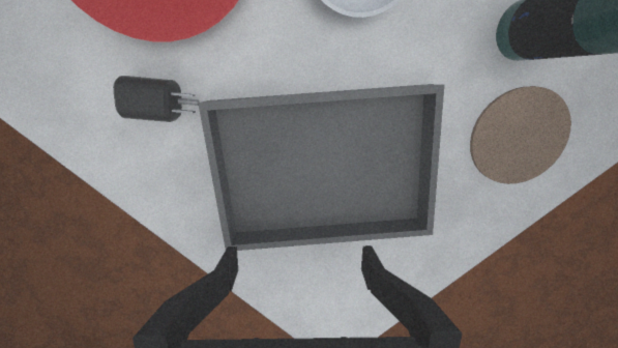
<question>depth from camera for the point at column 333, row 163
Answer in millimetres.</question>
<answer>262mm.</answer>
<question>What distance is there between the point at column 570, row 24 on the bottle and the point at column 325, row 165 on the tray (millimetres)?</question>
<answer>186mm.</answer>
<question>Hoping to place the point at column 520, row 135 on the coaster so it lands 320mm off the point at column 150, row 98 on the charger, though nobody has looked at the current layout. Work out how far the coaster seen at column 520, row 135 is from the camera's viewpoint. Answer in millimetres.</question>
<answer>260mm.</answer>
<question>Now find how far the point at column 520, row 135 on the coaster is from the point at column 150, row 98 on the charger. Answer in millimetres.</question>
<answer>311mm.</answer>
